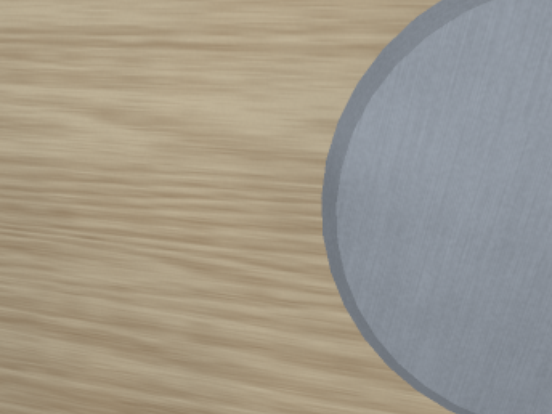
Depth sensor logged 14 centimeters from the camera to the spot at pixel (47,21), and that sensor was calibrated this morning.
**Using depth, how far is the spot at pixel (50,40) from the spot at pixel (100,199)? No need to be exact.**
3 centimeters

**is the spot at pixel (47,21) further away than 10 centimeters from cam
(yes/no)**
yes

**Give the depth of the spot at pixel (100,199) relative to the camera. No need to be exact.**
15 centimeters from the camera.

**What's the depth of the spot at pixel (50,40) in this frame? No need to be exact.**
14 centimeters.

